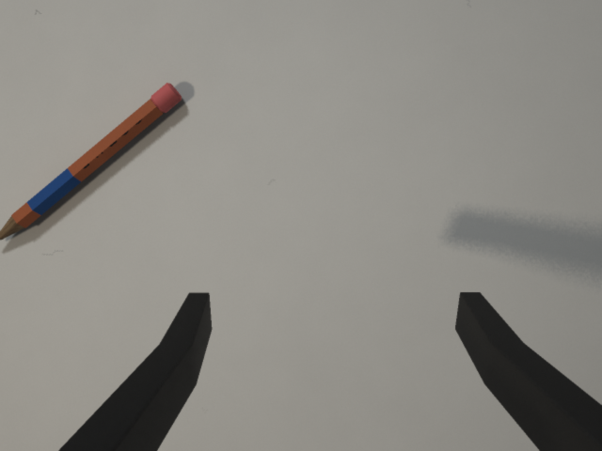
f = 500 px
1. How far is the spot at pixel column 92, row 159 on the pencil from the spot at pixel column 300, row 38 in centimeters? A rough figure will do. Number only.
11
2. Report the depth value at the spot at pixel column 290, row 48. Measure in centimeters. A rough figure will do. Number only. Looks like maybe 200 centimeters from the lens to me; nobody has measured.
23
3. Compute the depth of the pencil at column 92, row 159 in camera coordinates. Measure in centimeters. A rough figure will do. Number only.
23
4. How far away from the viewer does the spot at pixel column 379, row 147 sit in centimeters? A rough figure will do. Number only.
22
